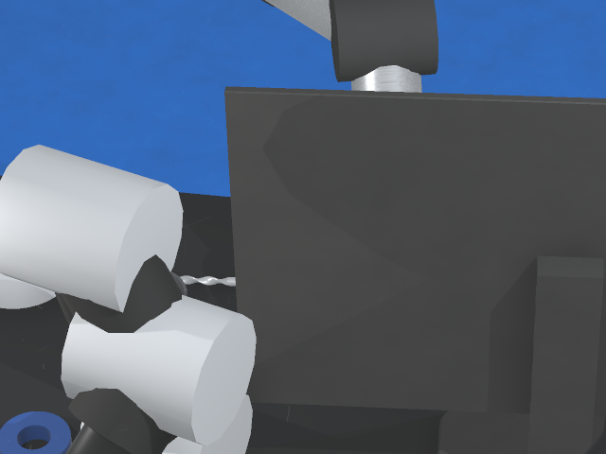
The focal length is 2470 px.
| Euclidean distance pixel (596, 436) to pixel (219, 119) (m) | 1.75 |
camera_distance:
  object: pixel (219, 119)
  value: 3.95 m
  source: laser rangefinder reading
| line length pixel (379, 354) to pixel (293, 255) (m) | 0.13 |
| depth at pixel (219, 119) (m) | 3.95 |
